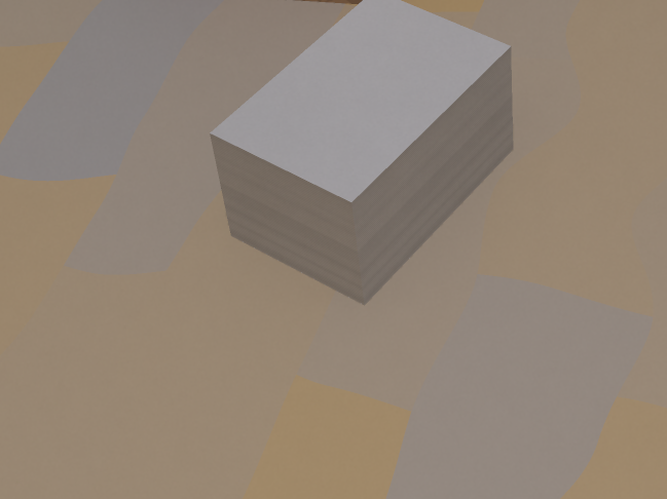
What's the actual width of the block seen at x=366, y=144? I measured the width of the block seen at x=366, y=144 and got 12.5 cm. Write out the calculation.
Real size = 12.5 cm (your figure)
Answer: 12.5 cm
